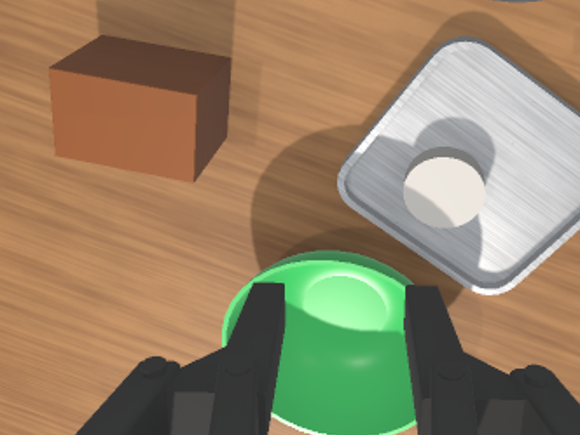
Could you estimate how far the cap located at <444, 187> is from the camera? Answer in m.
0.384 meters
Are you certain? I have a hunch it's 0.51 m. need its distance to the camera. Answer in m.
0.384 meters
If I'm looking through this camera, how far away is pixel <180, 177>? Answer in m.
0.368 meters
